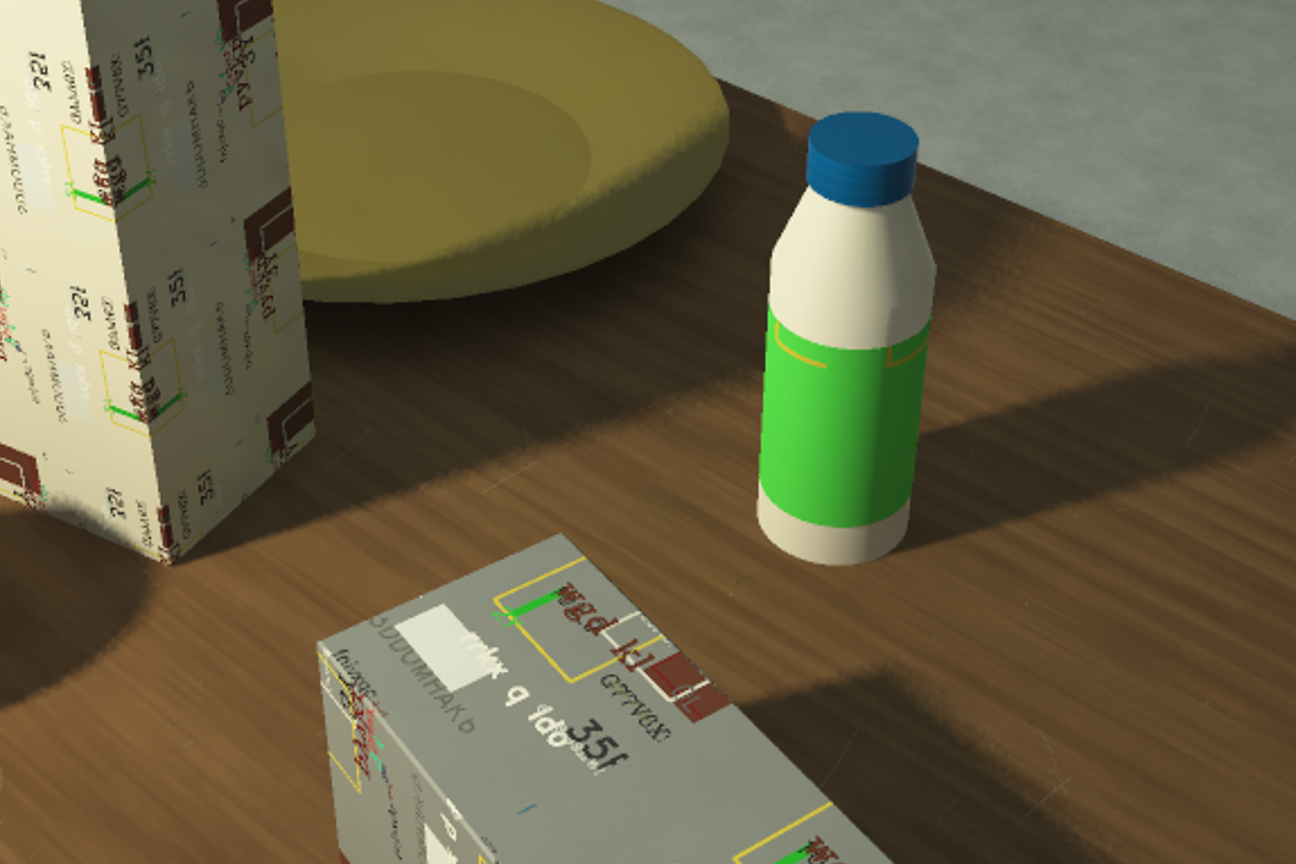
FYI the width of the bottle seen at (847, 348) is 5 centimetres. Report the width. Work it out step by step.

Physical size ≈ 5.0 cm (your figure)
There's nothing to calculate: the width is 5.0 cm.
